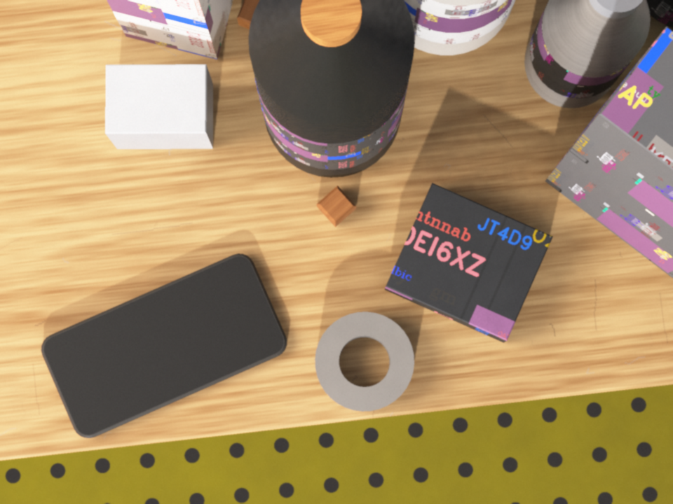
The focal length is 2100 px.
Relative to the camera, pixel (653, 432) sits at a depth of 216.5 cm.
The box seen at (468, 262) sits 130.4 cm from the camera.
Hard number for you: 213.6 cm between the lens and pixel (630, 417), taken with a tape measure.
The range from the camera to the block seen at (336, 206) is 130 cm.
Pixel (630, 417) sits 213.6 cm from the camera.
